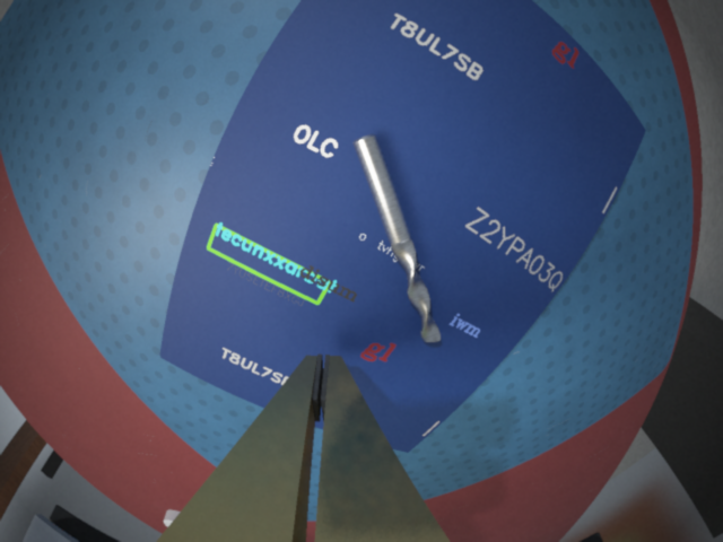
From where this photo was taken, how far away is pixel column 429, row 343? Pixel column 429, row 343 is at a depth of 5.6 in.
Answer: 5.6 in.
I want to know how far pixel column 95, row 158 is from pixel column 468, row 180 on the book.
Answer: Roughly 8 in.
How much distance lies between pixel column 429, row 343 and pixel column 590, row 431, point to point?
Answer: Roughly 12.1 in.
